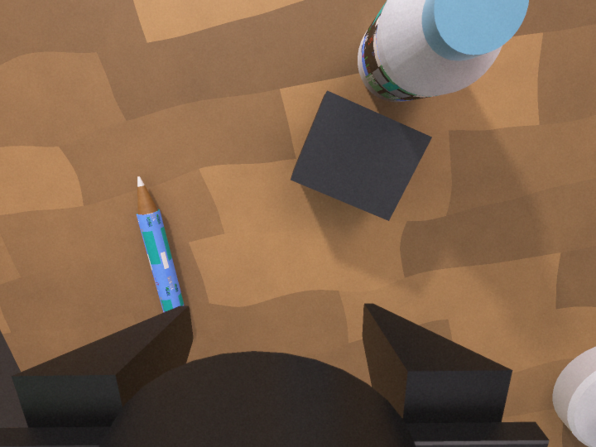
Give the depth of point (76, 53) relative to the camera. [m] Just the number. 0.22
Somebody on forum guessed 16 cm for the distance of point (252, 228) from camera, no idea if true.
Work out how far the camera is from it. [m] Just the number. 0.249
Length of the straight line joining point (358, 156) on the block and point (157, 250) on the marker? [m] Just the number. 0.149
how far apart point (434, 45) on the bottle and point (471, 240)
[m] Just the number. 0.161
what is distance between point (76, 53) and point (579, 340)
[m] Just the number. 0.406
